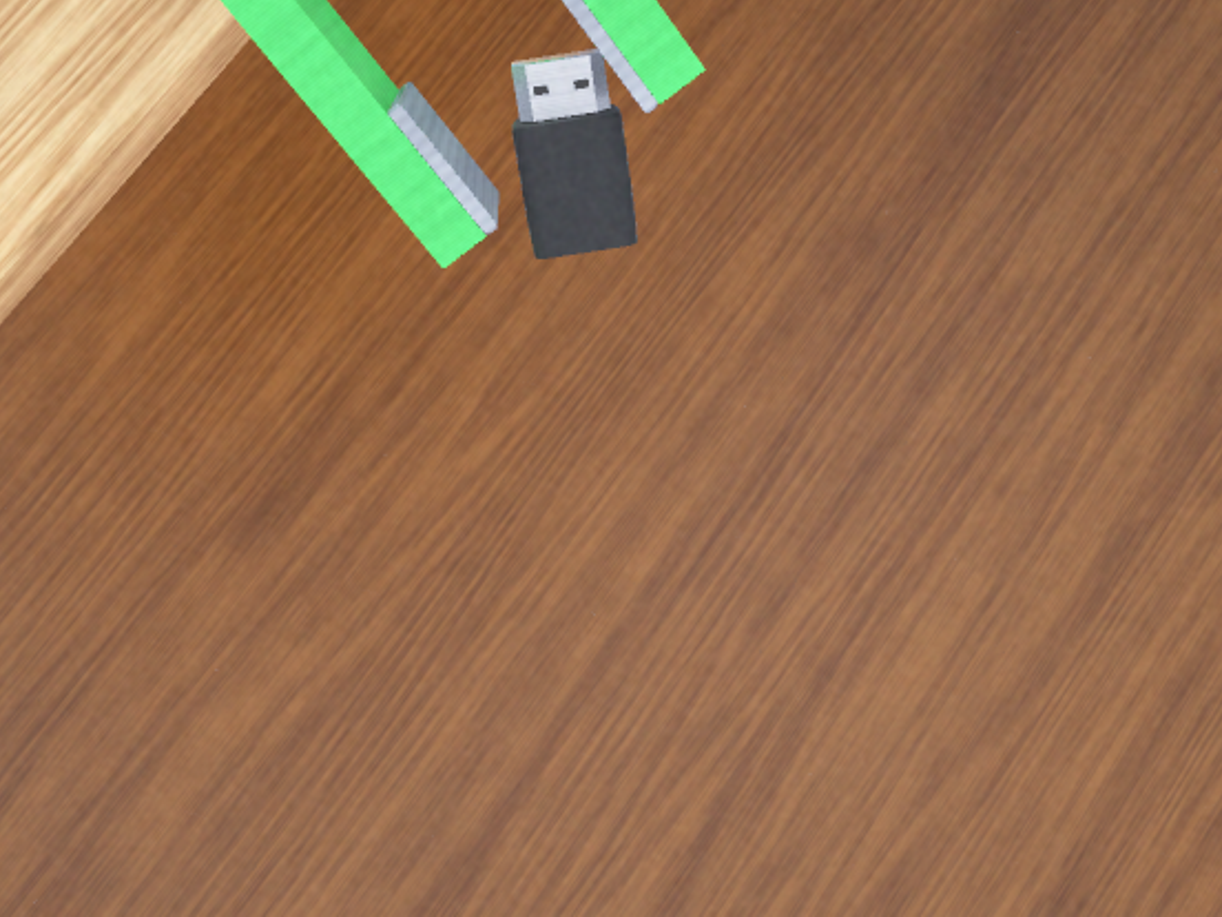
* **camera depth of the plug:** 215 mm
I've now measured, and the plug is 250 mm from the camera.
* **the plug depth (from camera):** 250 mm
